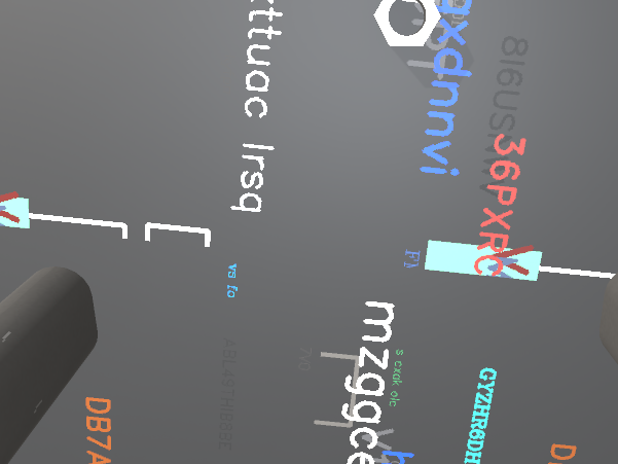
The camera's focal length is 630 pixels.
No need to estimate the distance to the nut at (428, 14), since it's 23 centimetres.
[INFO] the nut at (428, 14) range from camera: 23 centimetres
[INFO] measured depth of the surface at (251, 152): 26.3 centimetres
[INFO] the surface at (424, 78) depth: 24.8 centimetres
